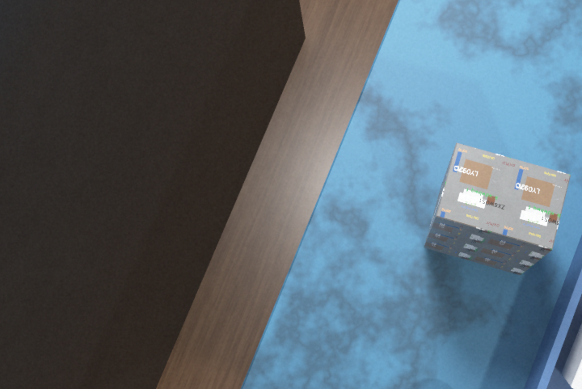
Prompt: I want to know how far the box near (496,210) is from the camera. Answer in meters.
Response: Looks like 0.775 meters.

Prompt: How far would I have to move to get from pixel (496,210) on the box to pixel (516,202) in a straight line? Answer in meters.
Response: About 0.017 meters apart.

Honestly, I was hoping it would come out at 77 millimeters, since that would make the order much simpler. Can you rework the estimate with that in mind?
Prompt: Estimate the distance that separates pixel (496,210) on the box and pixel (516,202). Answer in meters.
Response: About 0.017 meters.

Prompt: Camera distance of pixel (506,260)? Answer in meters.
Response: Close to 0.875 meters.

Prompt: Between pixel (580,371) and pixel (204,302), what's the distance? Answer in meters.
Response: Close to 1.046 meters.

